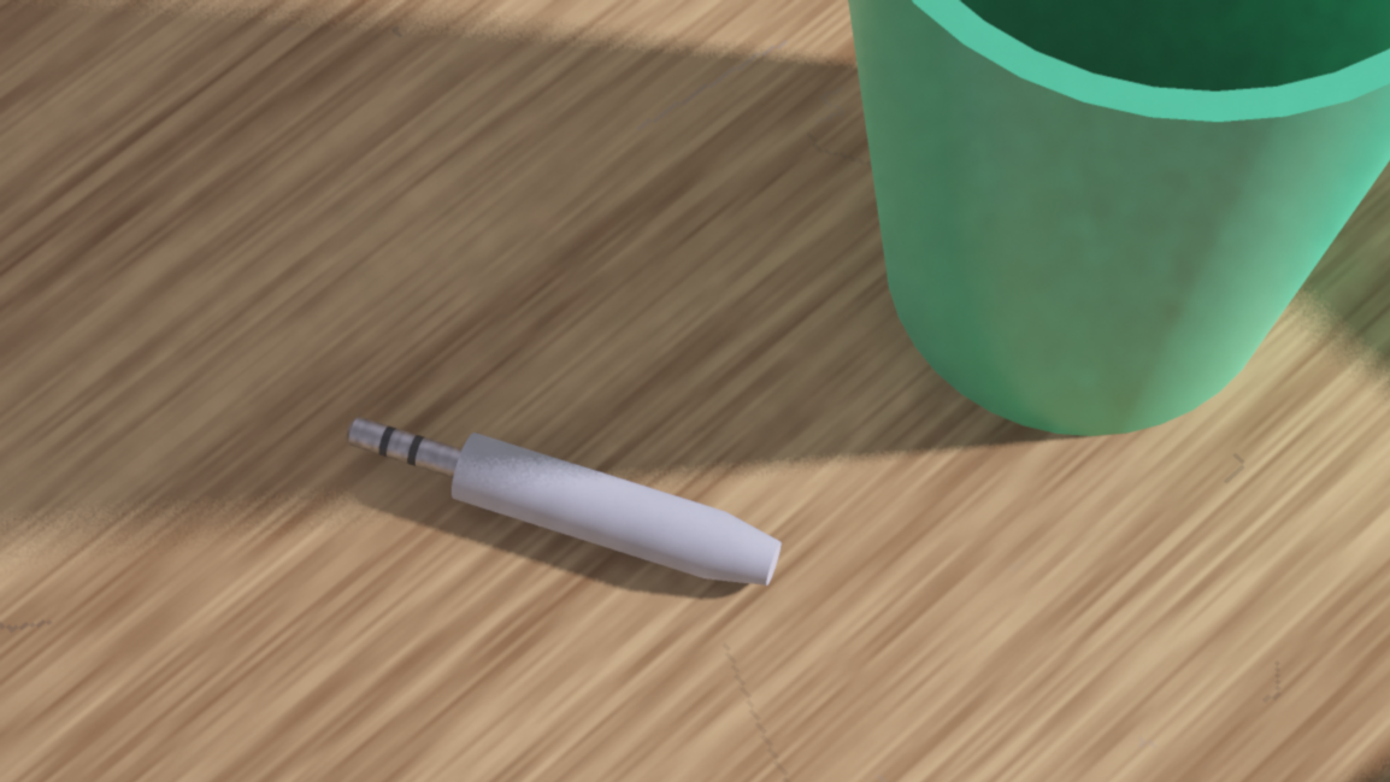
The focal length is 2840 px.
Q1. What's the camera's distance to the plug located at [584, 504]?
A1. 0.32 metres

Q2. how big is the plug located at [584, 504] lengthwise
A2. 0.051 metres

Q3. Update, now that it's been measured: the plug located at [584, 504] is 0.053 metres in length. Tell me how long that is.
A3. 0.053 metres

